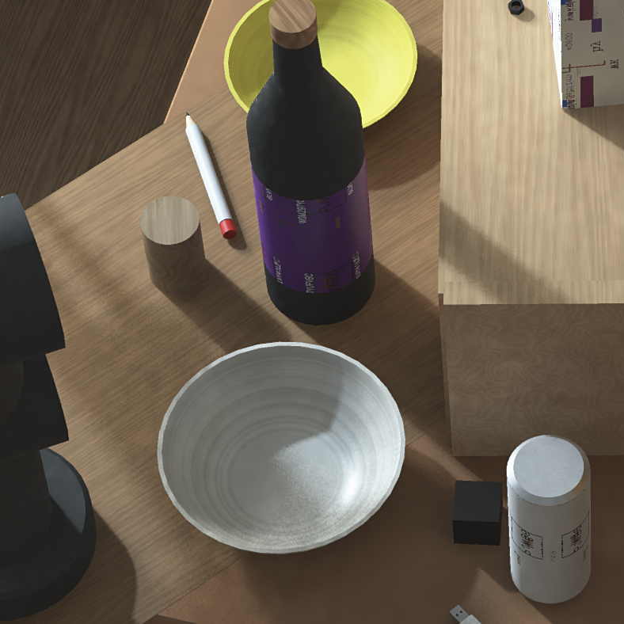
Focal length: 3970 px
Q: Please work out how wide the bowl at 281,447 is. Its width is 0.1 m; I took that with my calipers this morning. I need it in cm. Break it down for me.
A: Actual size: about 10.0 cm (from the question)
So the width is 10.0 cm.
